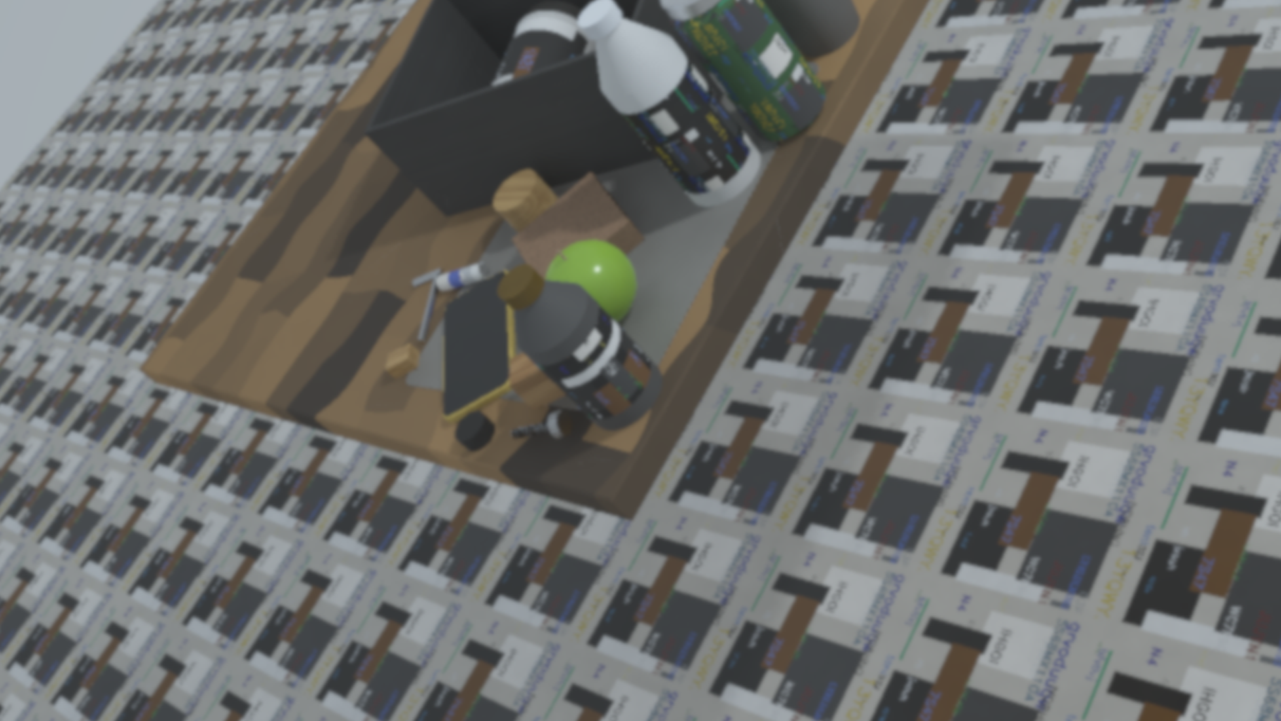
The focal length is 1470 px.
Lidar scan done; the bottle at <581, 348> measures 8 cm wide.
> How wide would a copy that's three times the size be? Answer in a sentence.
It works out to 24 cm.
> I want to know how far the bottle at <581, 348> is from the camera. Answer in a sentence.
The depth is 136.5 cm.
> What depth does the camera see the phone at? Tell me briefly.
164.7 cm from the camera.
